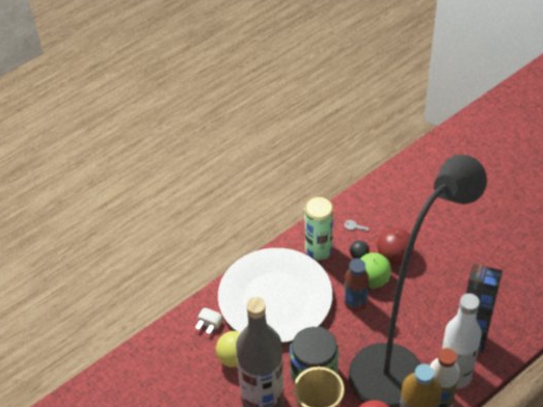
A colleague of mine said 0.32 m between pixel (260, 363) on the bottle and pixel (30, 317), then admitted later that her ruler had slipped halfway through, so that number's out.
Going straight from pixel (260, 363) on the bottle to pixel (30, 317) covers 1.35 m.
